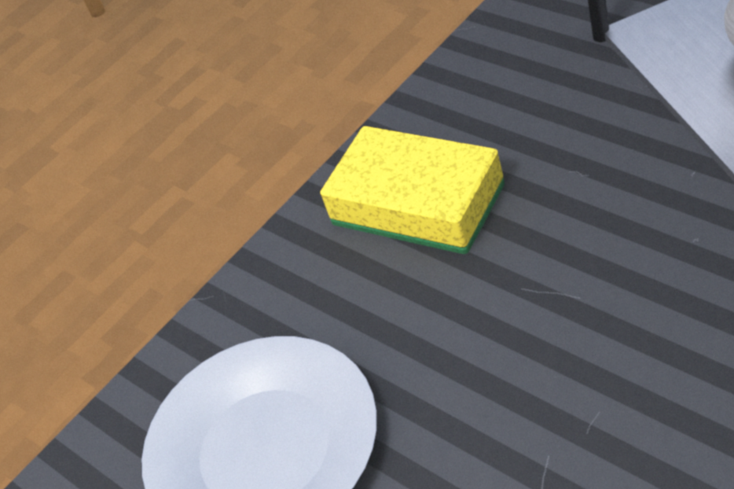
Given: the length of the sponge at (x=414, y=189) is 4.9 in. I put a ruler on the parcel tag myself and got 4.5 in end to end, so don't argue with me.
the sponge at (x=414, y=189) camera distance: 35.4 in.
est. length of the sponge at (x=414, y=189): 4.9 in.
